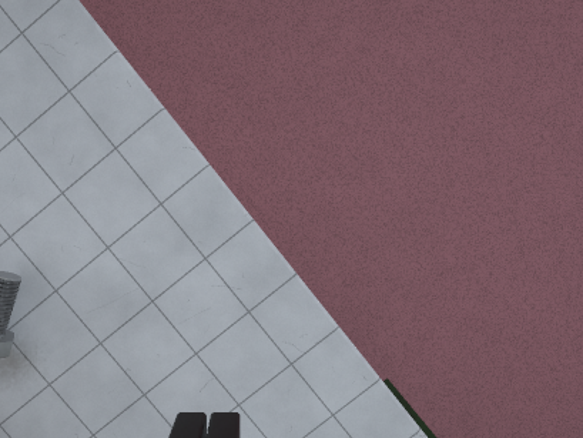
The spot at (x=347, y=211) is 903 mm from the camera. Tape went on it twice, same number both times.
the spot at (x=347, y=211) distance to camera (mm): 903
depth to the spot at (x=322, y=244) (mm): 897
